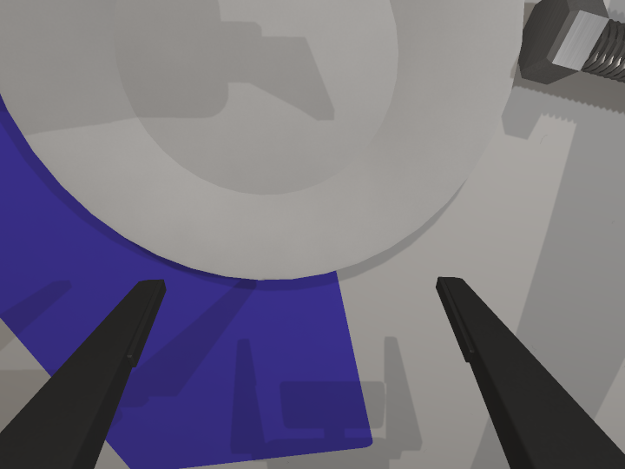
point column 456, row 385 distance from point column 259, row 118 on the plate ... 9.6 in
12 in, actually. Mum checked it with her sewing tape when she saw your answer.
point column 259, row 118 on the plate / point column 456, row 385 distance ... 12 in
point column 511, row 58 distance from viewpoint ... 8.1 in
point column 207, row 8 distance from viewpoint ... 8.2 in
